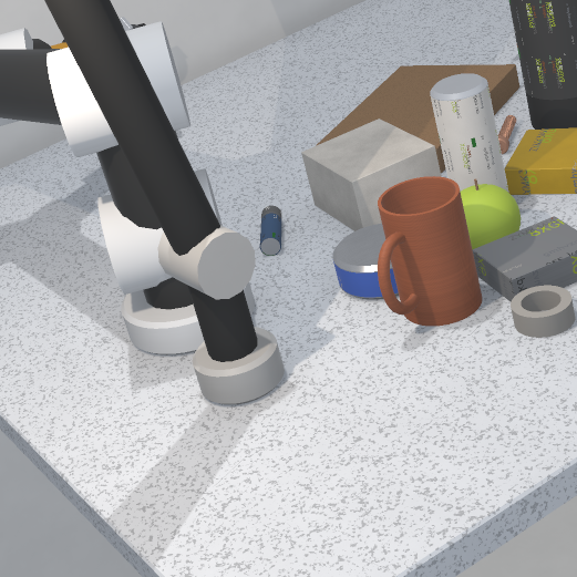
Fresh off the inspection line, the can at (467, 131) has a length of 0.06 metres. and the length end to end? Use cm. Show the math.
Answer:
True span ≈ 6.0 cm (from the question)
So the length is 6.0 cm.
